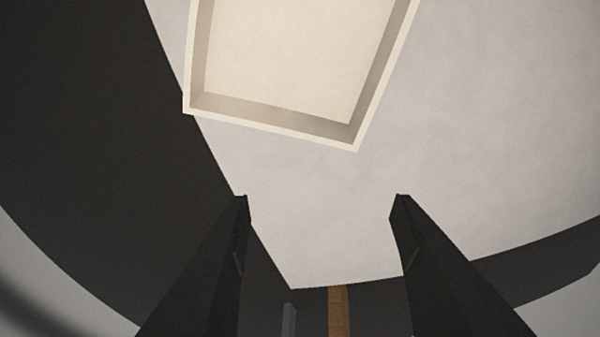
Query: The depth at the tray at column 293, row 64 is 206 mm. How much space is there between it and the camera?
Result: 206 mm.
